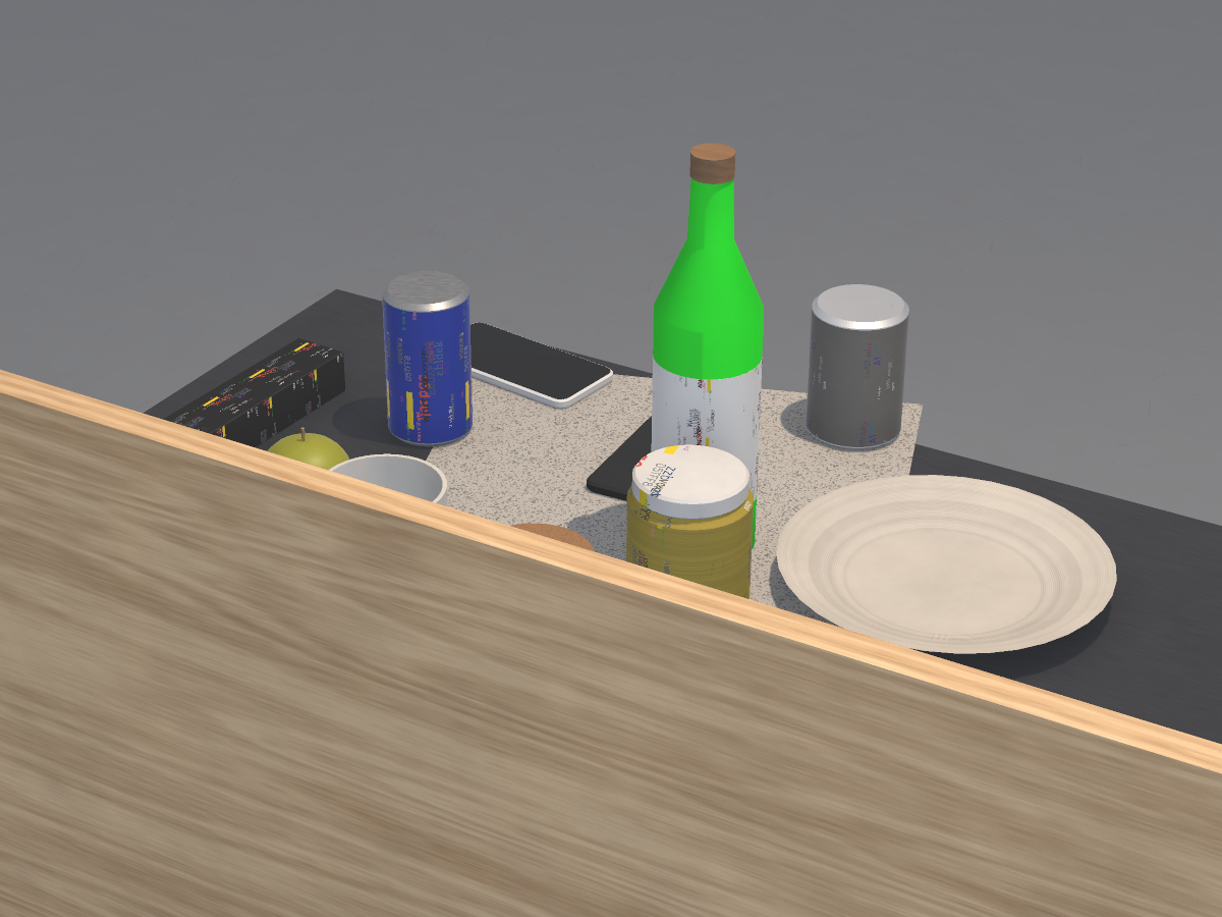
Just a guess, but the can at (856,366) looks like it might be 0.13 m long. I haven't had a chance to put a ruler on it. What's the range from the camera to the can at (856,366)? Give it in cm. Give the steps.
Physical size ≈ 12.7 cm
Opposite edges: (850, 449), (862, 285)
Size in the image = sqrt((862 - 850)^2 + (449 - 285)^2) = 164 px
Focal length ≈ 2470 px
Depth = focal length * physical size / size in the image = 2470 * 12.7 / 164 = 191.3 cm
